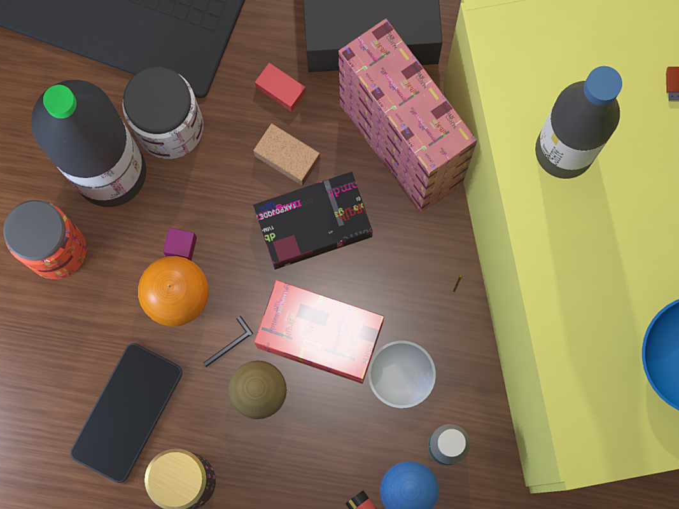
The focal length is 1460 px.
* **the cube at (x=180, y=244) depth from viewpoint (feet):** 5.6
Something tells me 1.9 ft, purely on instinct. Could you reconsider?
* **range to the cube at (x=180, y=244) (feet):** 5.6
